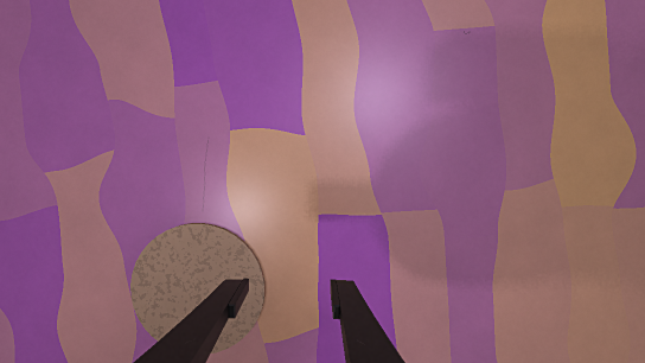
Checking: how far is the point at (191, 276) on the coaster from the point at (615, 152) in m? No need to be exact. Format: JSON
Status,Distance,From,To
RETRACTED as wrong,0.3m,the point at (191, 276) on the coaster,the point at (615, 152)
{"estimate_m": 0.32}

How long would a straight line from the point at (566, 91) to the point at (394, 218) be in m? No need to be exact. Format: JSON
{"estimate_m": 0.15}

